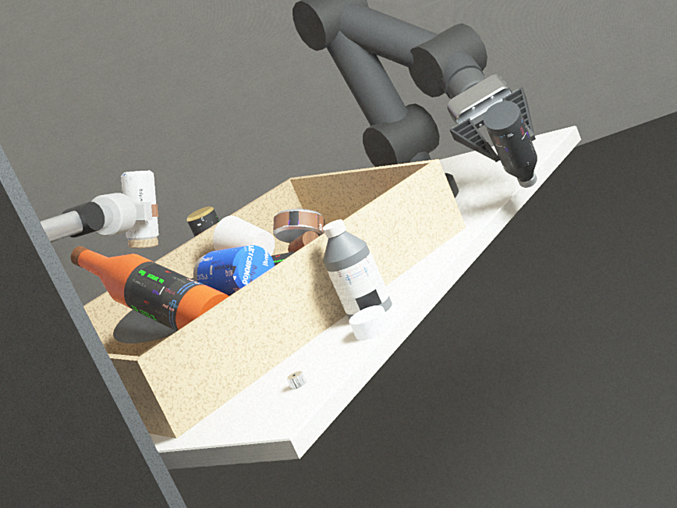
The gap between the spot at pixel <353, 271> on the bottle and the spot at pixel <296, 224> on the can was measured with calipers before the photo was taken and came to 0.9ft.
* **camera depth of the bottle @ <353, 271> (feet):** 5.1
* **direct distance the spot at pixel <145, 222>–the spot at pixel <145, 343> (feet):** 1
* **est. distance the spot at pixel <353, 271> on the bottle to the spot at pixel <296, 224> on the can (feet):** 0.9
